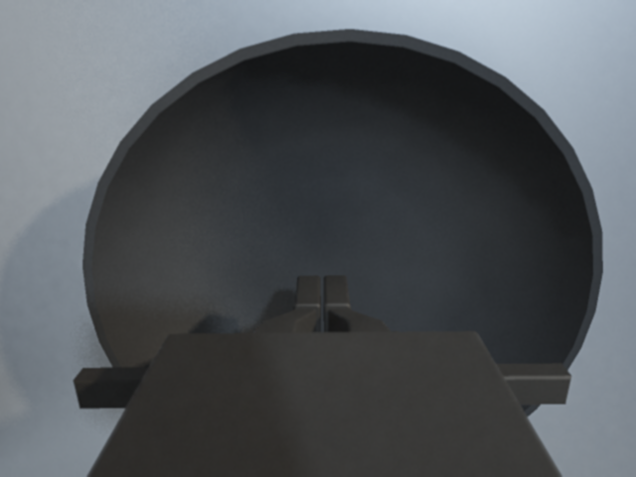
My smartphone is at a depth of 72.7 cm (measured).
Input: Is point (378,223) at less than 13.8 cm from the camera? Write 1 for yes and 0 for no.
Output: 0
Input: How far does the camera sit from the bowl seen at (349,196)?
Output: 17.4 cm
